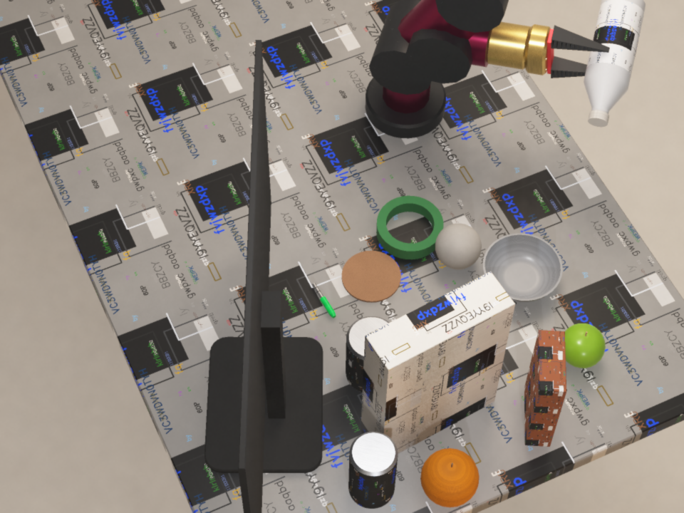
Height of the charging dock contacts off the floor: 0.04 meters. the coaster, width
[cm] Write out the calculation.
Distance from the camera ≈ 225.6 cm
Edges: (341, 276), (400, 276)
Span in pixels = 400 − 341 = 59 px
Focal length ≈ 1450 px
True span = distance from the camera × span in pixels ÷ focal length = 225.6 × 59 ÷ 1450 = 9.2 cm
